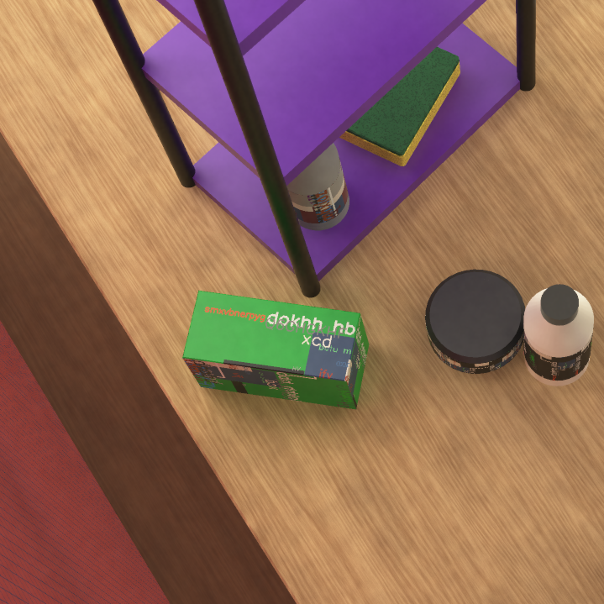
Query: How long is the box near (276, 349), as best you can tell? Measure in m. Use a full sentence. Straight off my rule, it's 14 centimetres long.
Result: The span of the box near (276, 349) along its longest direction is 0.14 m.
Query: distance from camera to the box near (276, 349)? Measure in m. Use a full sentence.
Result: The box near (276, 349) sits 1.21 m from the camera.
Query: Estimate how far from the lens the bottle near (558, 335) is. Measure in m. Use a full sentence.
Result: The camera is separated from the bottle near (558, 335) by 1.18 m.
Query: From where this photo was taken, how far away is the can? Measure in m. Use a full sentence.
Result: Measured from the camera, the can is 1.26 m away.
